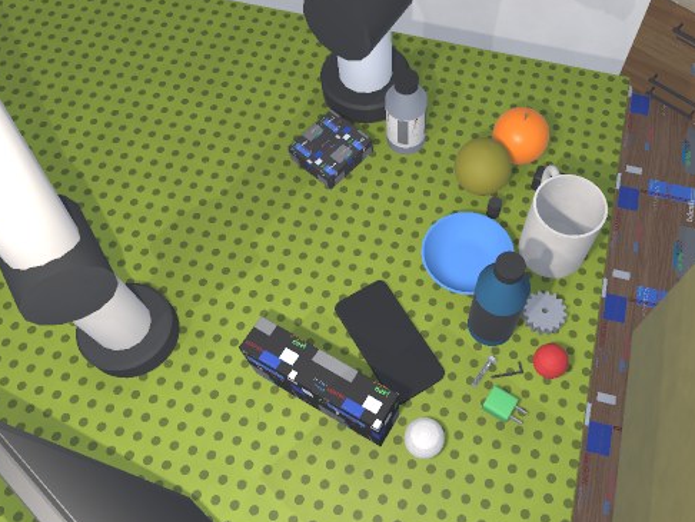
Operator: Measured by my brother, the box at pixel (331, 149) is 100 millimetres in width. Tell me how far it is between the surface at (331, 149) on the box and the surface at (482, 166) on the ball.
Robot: 232 millimetres
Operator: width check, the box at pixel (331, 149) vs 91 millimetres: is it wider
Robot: yes
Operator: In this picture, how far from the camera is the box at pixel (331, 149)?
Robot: 960 millimetres
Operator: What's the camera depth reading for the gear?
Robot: 888 millimetres
